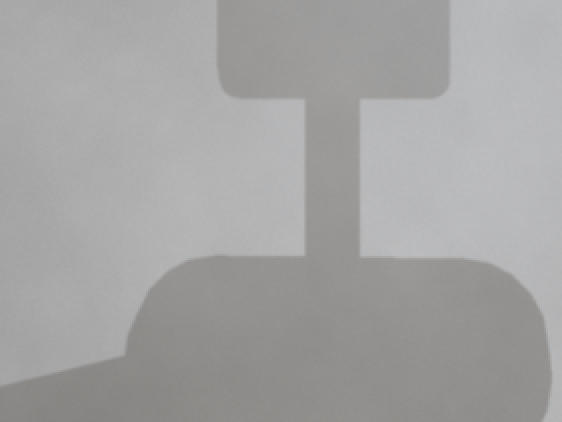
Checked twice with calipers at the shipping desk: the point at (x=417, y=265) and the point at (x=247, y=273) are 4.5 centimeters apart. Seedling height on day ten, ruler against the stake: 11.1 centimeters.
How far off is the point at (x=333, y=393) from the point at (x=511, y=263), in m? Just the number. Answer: 0.058
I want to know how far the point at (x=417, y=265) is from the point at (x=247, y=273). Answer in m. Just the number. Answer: 0.045
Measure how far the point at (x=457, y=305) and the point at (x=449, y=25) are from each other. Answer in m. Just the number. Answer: 0.075
